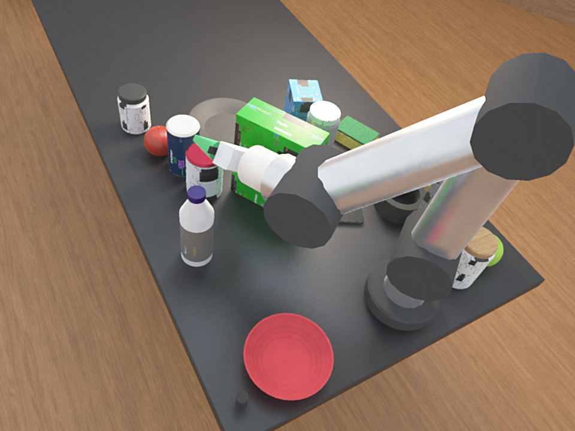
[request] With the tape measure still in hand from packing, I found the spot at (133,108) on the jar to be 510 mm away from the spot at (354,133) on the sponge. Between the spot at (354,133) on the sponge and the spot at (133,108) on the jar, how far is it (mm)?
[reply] 510 mm
